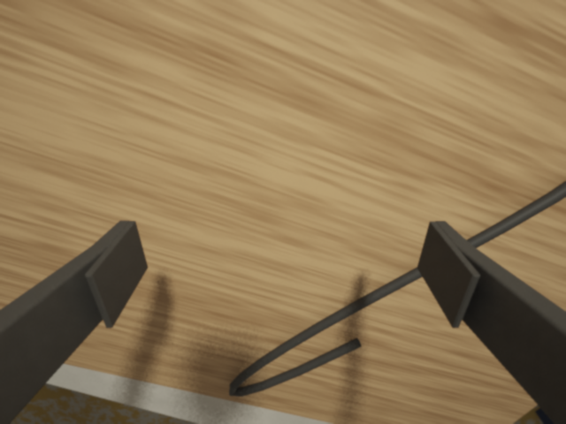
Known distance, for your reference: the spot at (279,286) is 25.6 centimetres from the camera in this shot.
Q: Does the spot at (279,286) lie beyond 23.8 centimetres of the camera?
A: yes
